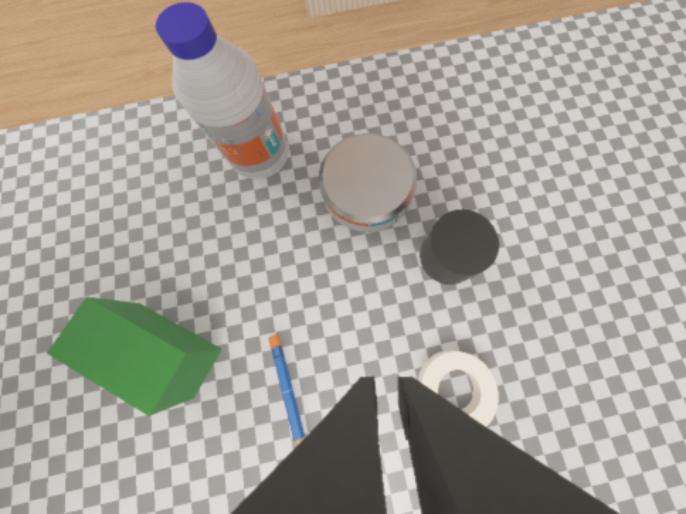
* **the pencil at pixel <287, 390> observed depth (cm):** 29
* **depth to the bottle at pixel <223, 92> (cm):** 22
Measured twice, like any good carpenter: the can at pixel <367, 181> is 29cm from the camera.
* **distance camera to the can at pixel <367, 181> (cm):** 29
